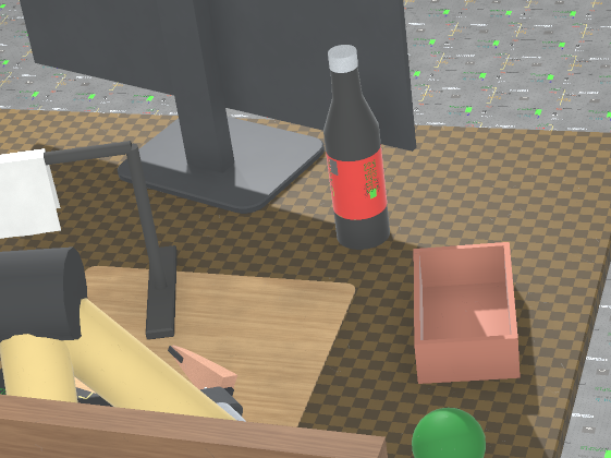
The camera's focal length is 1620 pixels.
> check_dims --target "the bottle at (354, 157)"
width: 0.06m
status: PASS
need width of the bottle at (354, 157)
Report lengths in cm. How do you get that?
Real span = 6.0 cm (from the question)
No estimate is needed, so the answer is 6.0 cm.
